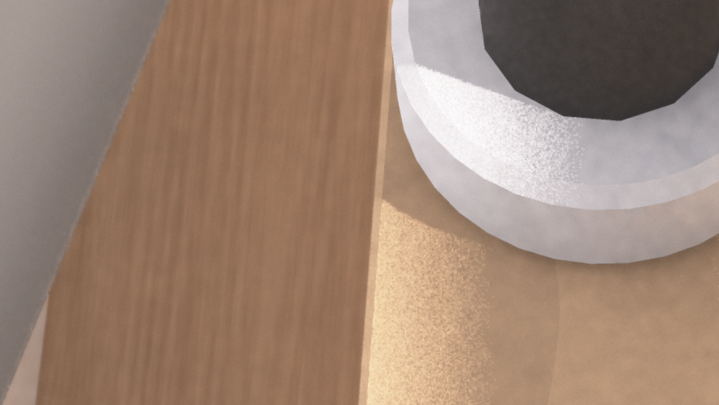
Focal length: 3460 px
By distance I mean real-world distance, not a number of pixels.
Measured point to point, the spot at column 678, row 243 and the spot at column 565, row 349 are 1.4in apart.
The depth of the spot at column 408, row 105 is 30.4in.
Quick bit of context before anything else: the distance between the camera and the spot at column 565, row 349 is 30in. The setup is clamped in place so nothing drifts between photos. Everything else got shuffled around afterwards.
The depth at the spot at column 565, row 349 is 30in.
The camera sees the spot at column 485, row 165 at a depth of 29.4in.
